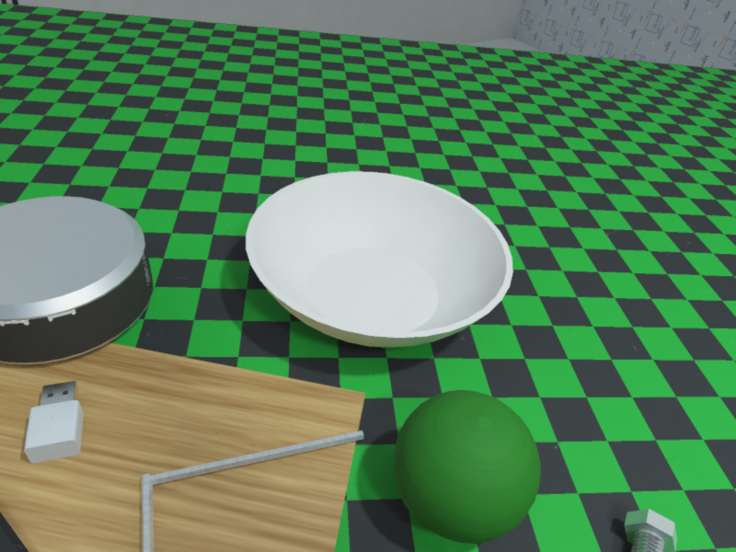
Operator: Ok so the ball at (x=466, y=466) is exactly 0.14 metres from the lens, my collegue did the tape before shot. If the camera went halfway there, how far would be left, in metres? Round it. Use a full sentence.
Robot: Going by the figure you gave, it's 0.07 metres.
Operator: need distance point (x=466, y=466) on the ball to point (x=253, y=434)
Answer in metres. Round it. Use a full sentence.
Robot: The Euclidean distance from point (x=466, y=466) on the ball to point (x=253, y=434) measures 0.08 metres.
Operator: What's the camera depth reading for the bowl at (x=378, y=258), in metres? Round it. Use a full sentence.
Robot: The bowl at (x=378, y=258) has a depth from the camera of 0.26 metres.
